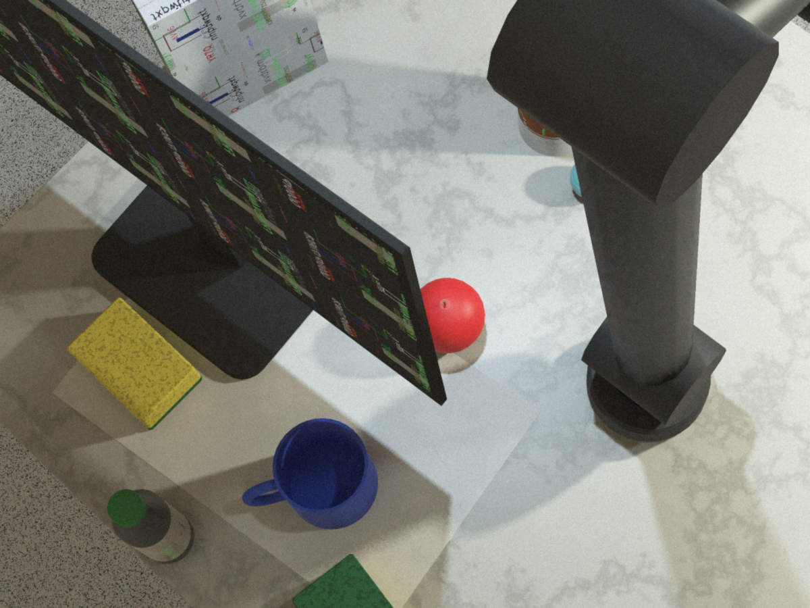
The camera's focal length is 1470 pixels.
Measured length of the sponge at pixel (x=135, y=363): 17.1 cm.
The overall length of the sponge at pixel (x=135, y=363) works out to 17.1 cm.
